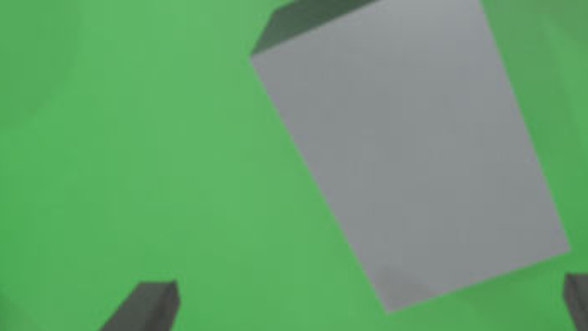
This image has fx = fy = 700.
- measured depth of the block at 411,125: 16.3 cm
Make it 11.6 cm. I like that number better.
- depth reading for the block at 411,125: 16.3 cm
